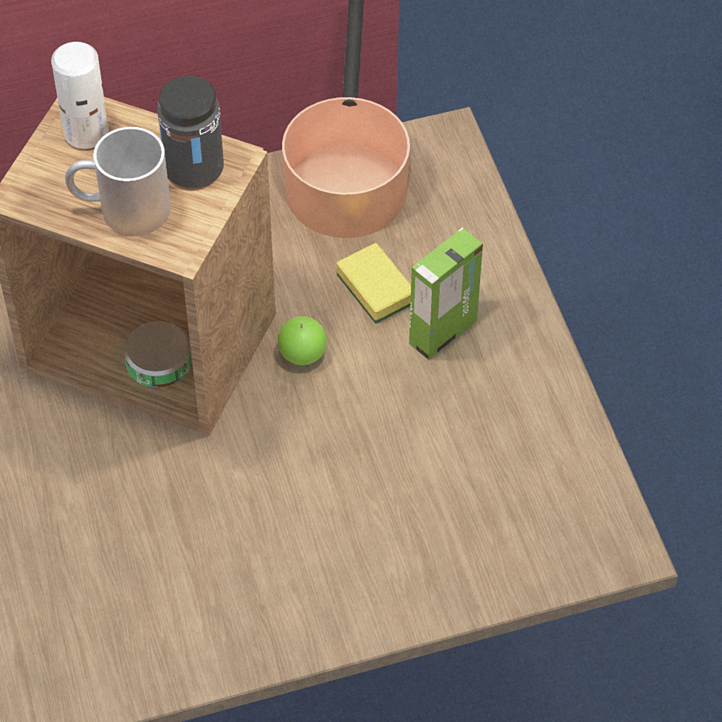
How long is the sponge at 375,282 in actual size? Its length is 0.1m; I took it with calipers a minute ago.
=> 0.1m.
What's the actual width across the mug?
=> 0.12m.
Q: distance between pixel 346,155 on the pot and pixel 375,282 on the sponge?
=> 0.24m.
